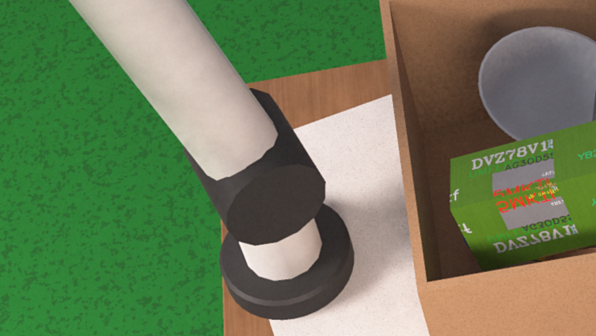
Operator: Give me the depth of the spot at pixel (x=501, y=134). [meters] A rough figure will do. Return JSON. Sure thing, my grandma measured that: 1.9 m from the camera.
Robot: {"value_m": 1.9}
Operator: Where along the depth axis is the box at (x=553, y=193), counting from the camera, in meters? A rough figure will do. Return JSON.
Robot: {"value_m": 1.6}
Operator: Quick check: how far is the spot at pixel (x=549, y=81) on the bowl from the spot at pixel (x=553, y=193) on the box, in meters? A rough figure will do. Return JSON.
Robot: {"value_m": 0.2}
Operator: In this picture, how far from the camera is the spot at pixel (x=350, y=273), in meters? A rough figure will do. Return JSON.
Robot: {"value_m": 1.8}
